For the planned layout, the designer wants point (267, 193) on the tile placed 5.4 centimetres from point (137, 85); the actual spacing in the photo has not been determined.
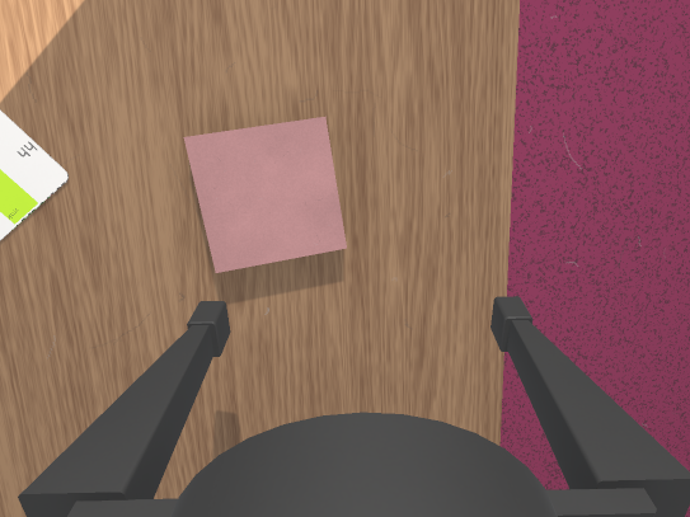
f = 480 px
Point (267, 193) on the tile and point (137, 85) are 6.3 centimetres apart.
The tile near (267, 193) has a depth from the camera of 19.4 centimetres.
